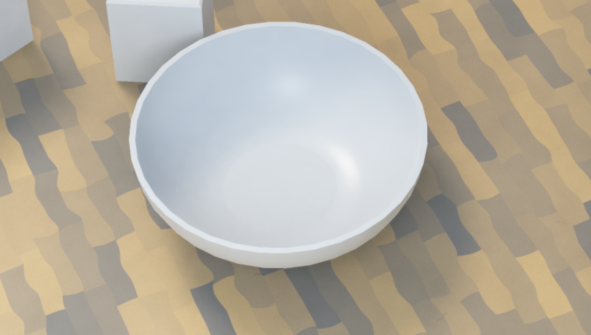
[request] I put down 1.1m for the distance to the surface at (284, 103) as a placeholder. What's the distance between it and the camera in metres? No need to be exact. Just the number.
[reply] 1.02
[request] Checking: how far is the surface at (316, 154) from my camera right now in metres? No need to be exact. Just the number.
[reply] 1
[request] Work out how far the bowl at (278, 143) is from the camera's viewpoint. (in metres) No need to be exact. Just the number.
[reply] 1.01
